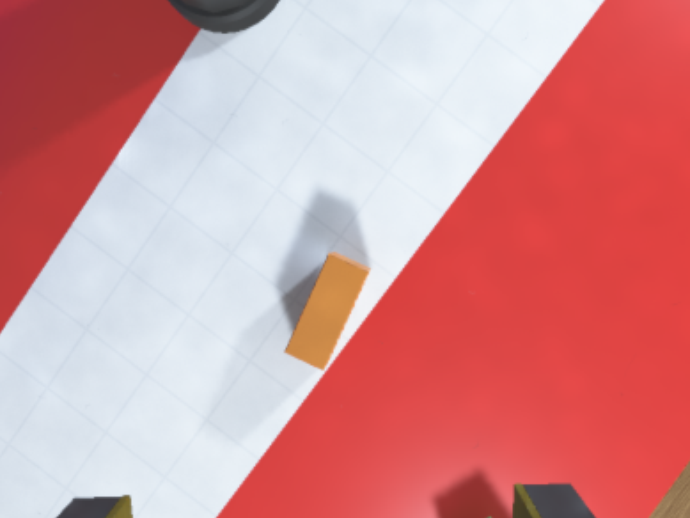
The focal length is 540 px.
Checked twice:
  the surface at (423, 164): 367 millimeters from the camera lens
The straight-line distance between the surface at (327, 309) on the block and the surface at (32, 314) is 227 millimeters.
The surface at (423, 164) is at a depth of 367 millimeters.
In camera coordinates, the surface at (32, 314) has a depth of 398 millimeters.
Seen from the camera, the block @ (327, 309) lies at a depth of 339 millimeters.
